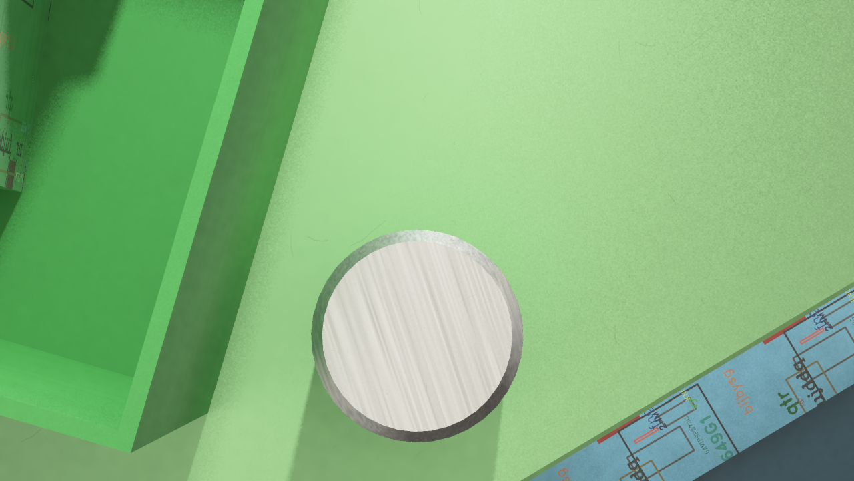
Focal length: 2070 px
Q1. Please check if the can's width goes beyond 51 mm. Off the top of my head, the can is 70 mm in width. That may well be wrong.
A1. Yes.

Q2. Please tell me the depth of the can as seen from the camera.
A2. 718 mm from the camera.

